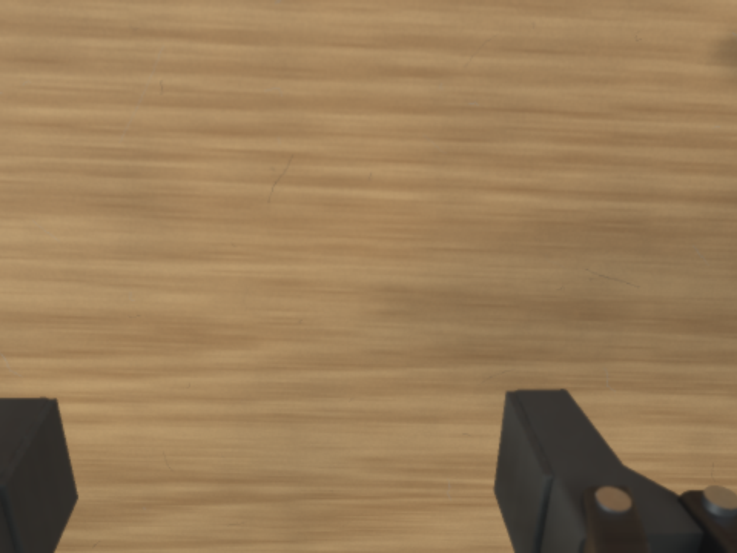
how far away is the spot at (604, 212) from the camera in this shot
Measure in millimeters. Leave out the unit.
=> 175
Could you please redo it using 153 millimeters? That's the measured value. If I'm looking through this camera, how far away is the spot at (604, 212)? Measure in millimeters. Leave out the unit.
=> 153
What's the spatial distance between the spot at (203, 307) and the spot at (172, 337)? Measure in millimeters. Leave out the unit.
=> 11
